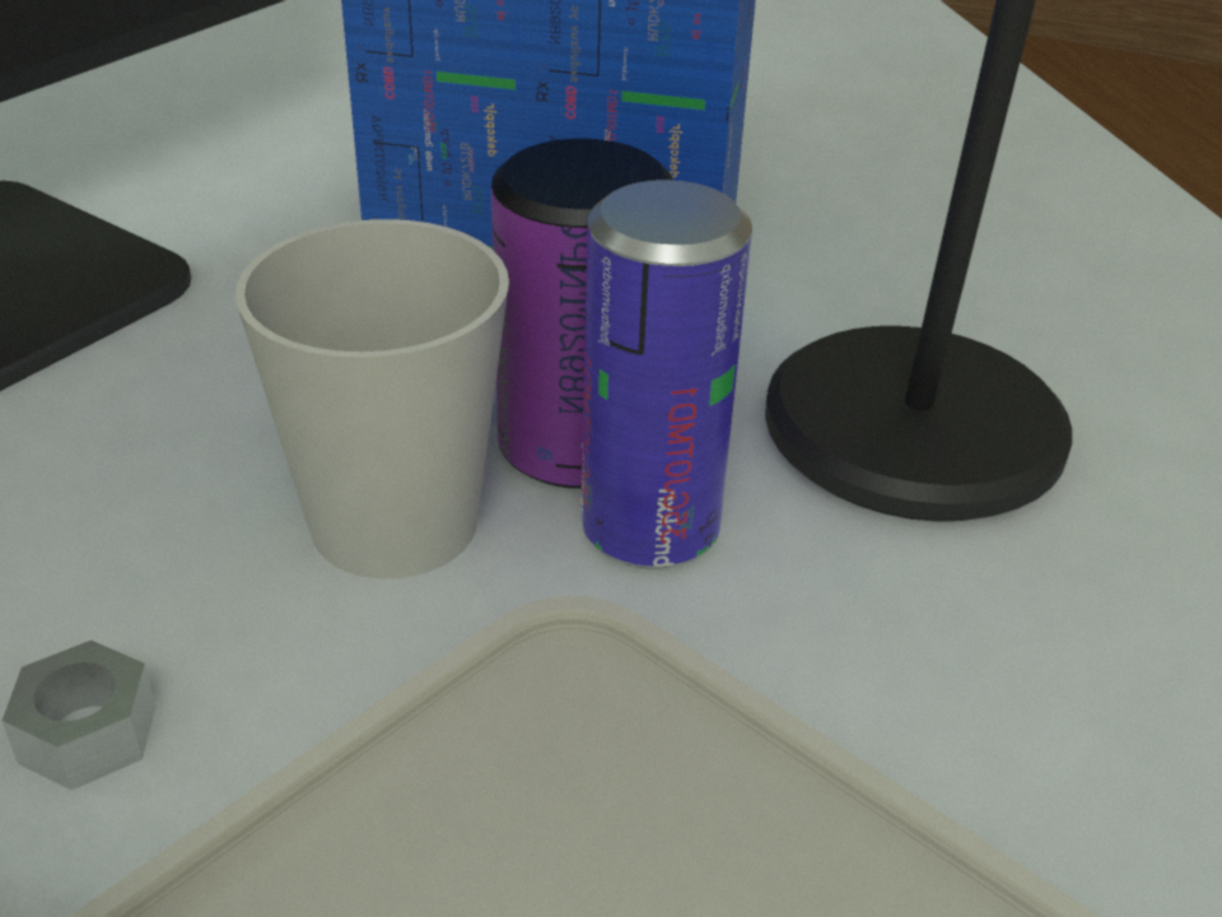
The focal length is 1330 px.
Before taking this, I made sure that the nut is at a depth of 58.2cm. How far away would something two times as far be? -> 116.4cm
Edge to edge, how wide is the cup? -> 10.6cm
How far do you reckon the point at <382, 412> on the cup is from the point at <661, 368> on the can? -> 12.4cm
